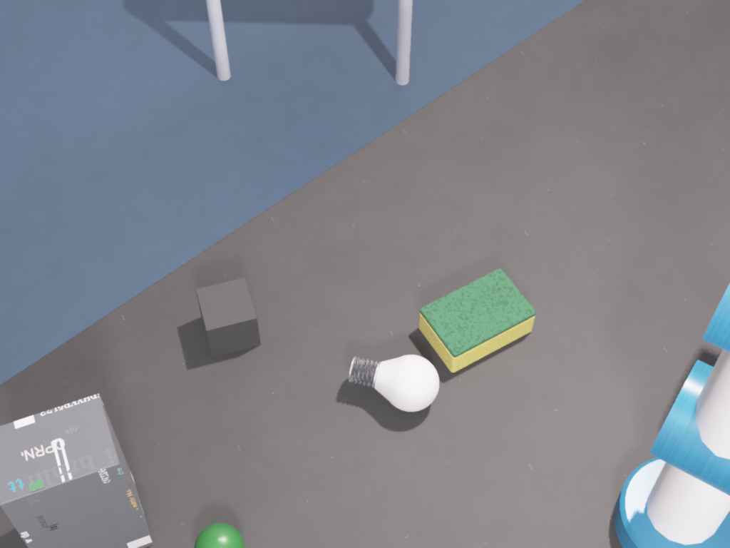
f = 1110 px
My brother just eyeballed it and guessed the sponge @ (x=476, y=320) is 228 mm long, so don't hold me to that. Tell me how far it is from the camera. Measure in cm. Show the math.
Physical span ≈ 10.1 cm
Edge pixels: (430, 343), (522, 295)
Span in the image = √((522 - 430)² + (343 - 295)²) = 104 px
Distance = focal length · physical span / span in the image = 1110 · 10.1 / 104 = 107.8 cm
